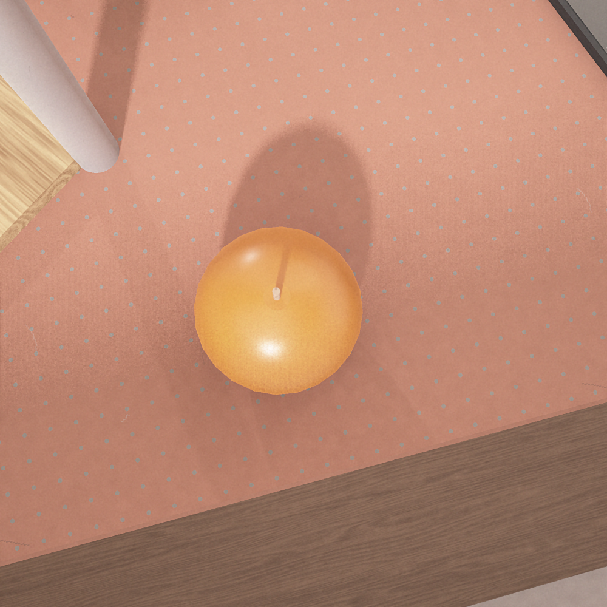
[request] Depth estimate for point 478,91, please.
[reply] about 286 millimetres
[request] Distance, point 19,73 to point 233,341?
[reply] about 109 millimetres
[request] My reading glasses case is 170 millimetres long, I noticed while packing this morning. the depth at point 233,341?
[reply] about 211 millimetres
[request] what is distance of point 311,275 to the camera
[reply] about 212 millimetres
